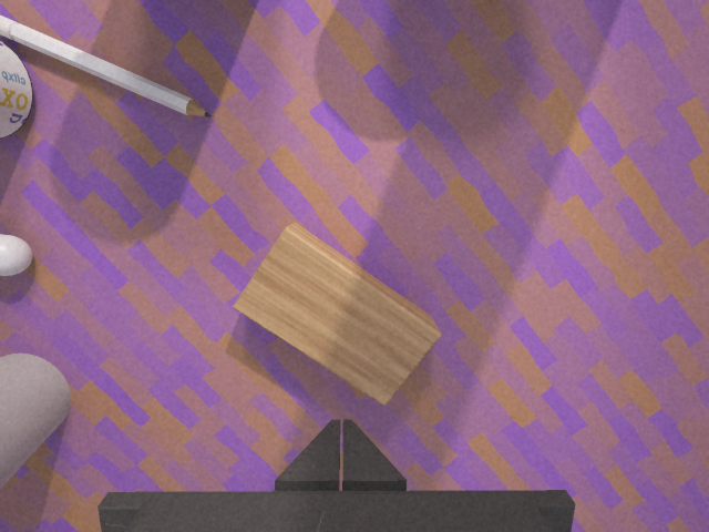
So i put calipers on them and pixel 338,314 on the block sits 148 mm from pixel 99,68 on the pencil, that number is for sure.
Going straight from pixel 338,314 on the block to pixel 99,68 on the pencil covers 148 mm.
